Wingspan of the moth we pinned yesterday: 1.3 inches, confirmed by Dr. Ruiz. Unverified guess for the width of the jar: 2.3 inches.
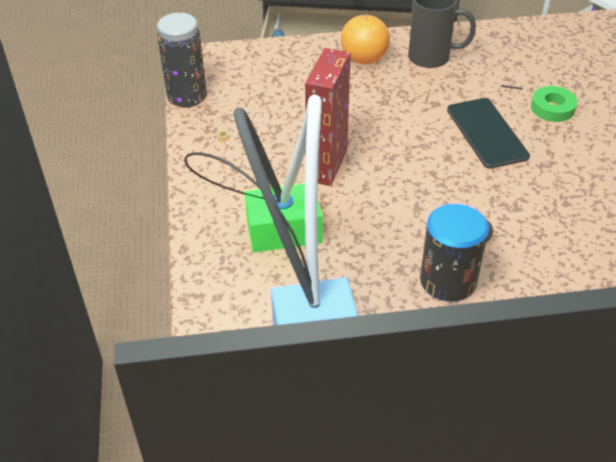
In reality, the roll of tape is 2.6 inches wide.
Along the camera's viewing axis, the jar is 50.2 inches out.
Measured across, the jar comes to 2.5 inches.
